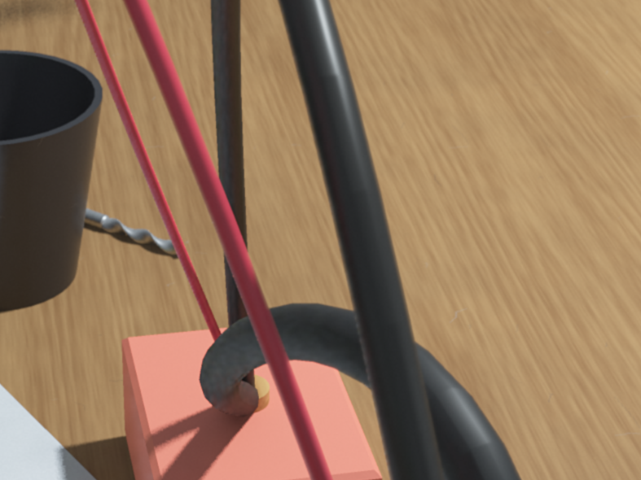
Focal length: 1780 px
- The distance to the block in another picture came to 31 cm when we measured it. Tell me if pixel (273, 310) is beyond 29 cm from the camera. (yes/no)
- yes
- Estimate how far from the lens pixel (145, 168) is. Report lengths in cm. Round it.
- roughly 48 cm
